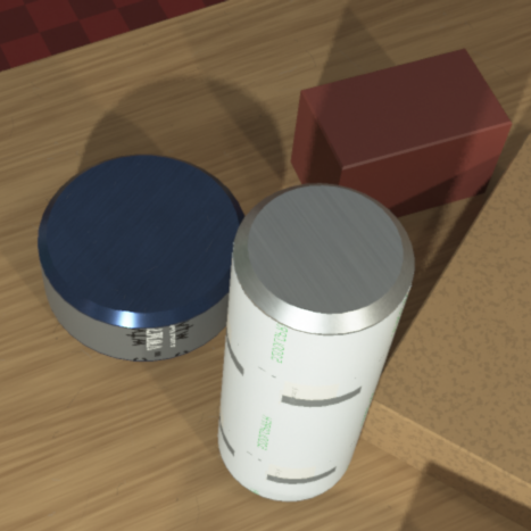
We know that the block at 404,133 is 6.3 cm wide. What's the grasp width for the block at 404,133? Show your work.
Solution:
Actual size = 6.3 cm, as given
So the width is 6.3 cm.
